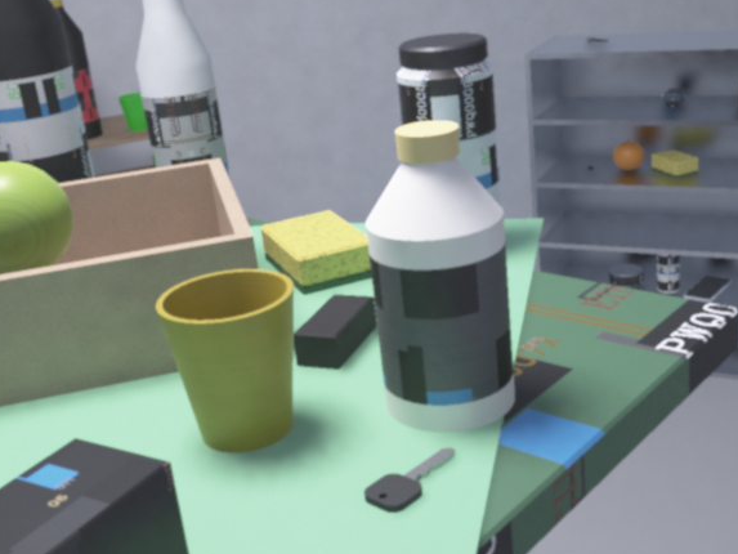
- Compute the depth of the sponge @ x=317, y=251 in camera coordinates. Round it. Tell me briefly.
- Looks like 69 centimetres.
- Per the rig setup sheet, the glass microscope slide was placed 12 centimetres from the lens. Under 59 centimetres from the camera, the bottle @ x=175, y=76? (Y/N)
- N
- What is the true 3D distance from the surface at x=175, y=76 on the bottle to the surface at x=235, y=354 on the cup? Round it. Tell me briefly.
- Somewhere around 38 centimetres.
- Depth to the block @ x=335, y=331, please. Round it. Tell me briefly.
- Estimated at 58 centimetres.
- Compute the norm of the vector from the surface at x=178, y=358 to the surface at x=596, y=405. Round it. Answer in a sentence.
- It comes to 21 centimetres.
